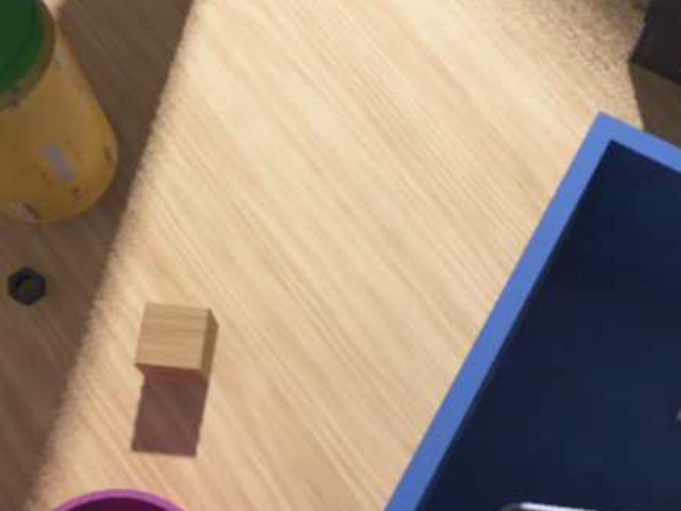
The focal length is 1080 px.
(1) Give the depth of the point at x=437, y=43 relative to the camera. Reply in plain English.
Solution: Maybe 584mm.
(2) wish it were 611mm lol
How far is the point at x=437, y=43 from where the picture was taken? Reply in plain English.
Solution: Approximately 584mm.
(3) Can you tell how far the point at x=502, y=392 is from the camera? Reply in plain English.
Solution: 515mm.
